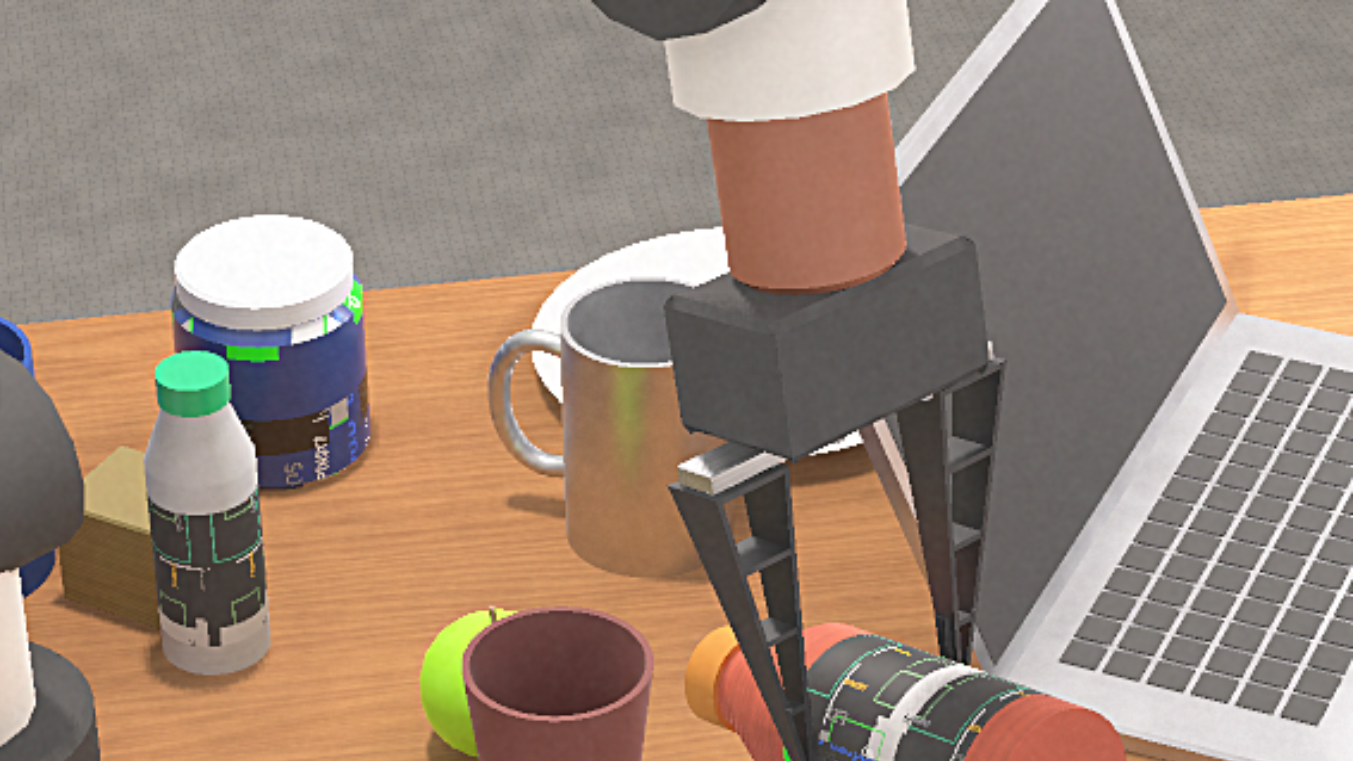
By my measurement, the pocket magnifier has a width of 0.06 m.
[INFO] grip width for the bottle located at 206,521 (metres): 0.04
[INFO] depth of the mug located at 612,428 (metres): 1.7
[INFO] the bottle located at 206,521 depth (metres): 1.64
